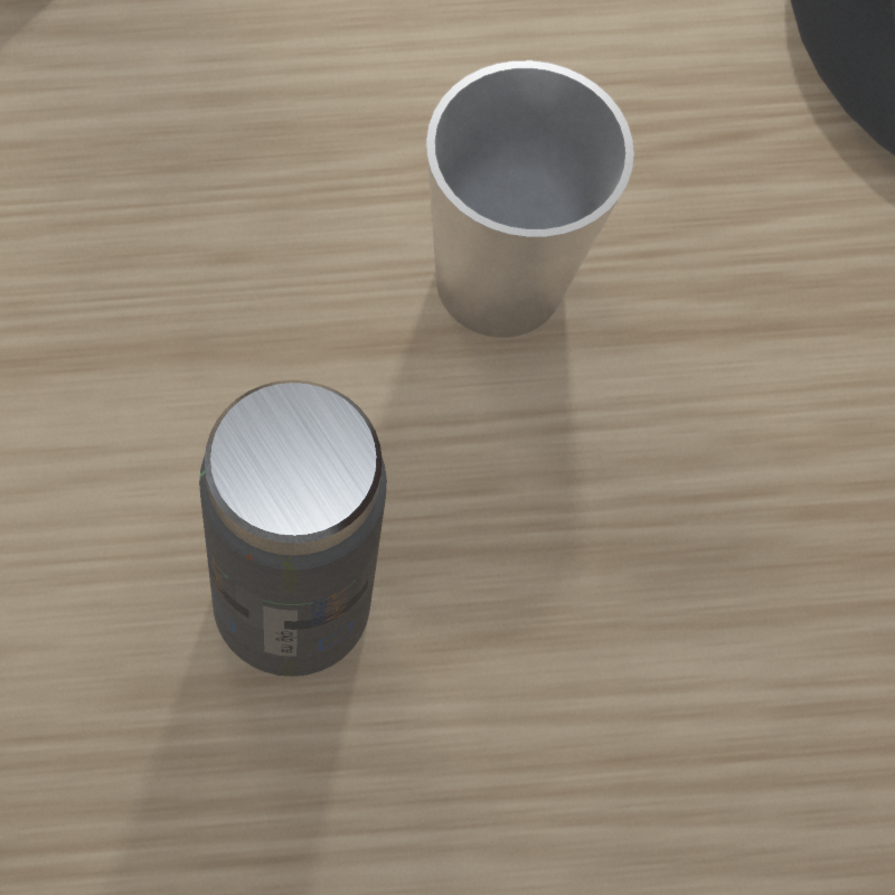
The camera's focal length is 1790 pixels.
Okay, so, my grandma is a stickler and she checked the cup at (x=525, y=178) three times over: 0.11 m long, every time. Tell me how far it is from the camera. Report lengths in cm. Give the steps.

True size ≈ 11.0 cm (given)
Opposite edges: (442, 302), (573, 72)
Size in the image = √((573 - 442)² + (302 - 72)²) = 265 px
Distance from the camera = focal length · true size / size in the image = 1790 · 11.0 / 265 = 74.3 cm
